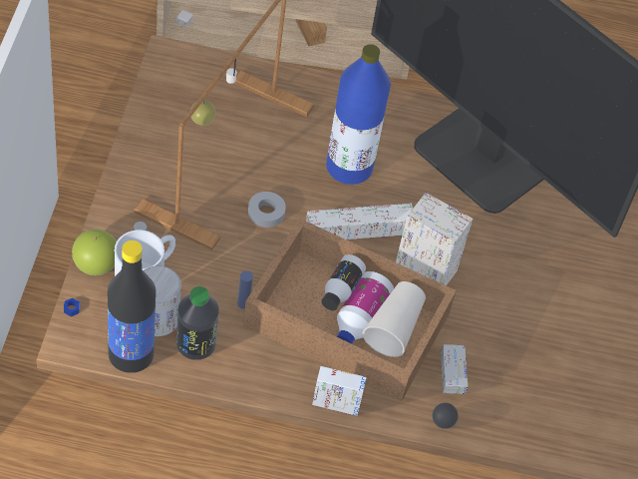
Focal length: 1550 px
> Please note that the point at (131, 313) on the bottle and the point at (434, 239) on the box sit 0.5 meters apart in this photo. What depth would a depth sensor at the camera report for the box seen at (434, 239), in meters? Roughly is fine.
2.4 meters
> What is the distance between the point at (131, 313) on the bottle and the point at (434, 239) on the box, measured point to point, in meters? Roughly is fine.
0.5 meters
